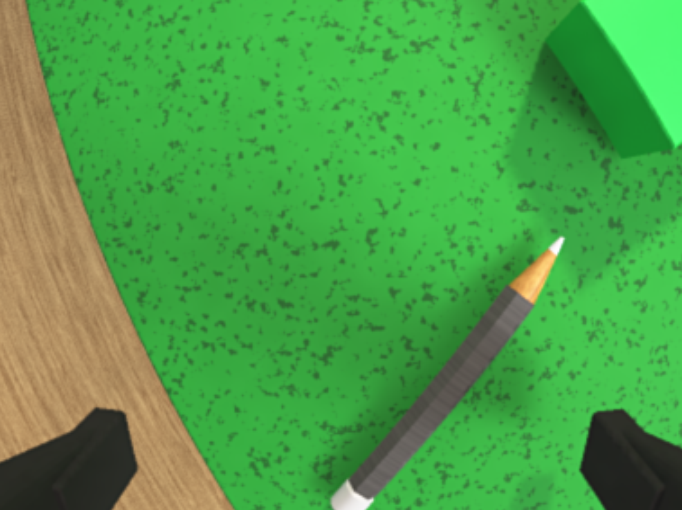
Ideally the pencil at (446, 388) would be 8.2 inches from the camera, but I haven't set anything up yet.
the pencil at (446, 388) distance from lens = 4.5 inches
